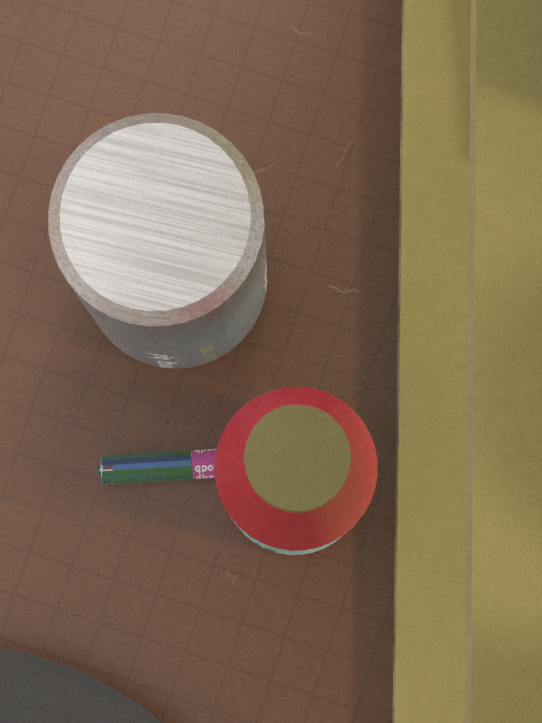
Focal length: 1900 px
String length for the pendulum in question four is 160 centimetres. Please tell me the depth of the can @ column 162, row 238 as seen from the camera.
57.3 centimetres

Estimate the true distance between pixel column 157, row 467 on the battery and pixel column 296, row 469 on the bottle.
15.3 centimetres

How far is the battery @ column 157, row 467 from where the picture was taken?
67.7 centimetres

